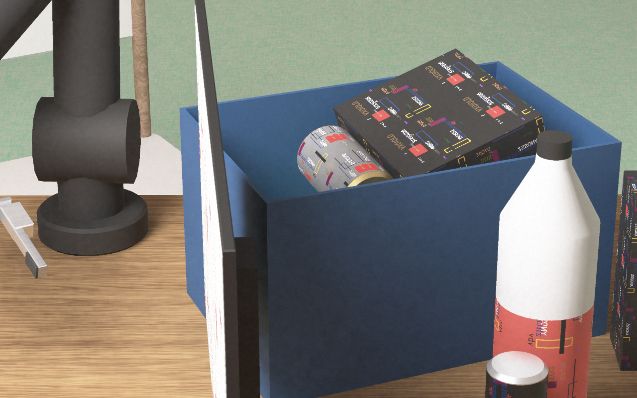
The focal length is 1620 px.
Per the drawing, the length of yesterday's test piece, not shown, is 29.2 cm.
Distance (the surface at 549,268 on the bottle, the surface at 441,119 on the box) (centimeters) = 30.8
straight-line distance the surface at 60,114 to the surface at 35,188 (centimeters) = 108.5
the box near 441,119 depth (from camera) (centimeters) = 166
